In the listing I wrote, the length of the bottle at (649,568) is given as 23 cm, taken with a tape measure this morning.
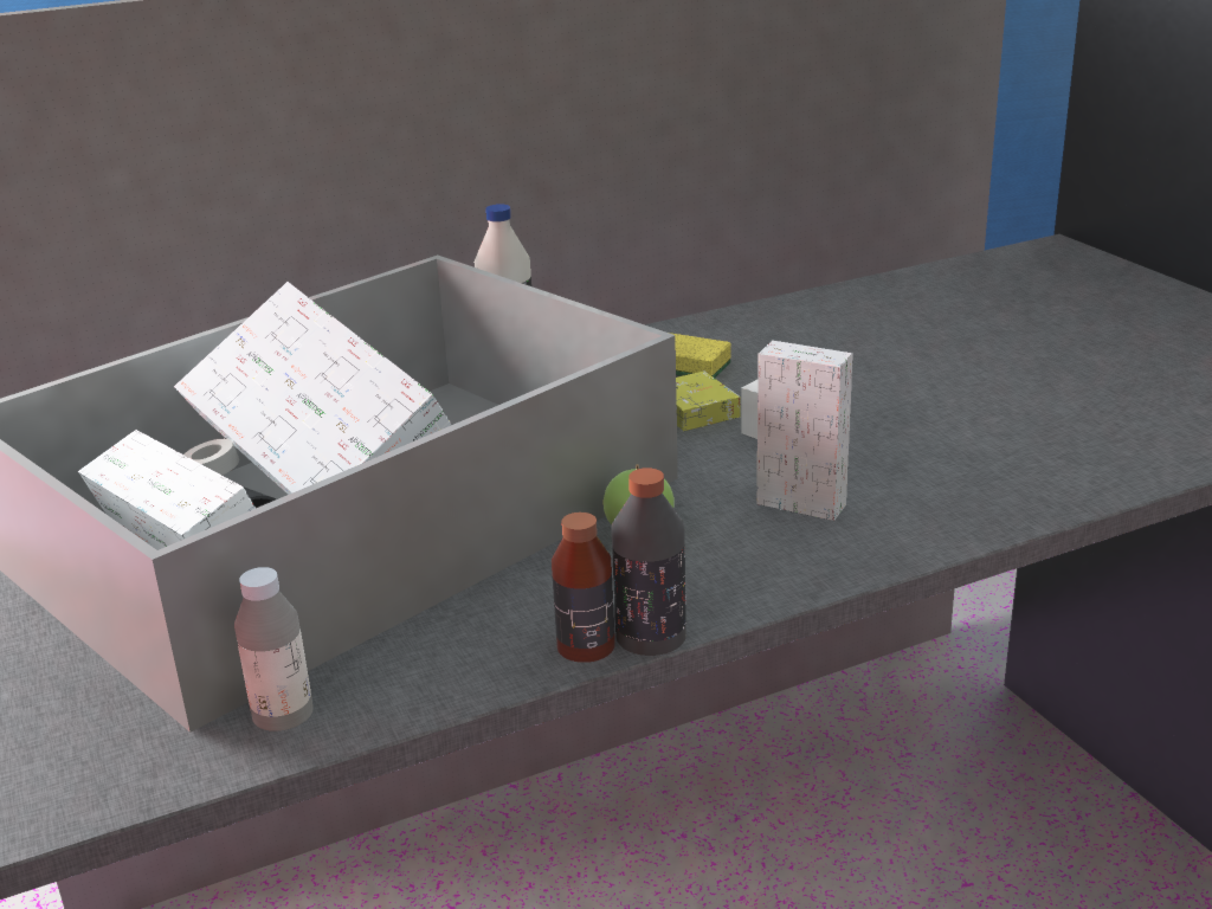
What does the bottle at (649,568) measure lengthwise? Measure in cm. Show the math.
True size ≈ 23.0 cm (given)
So the length is 23.0 cm.
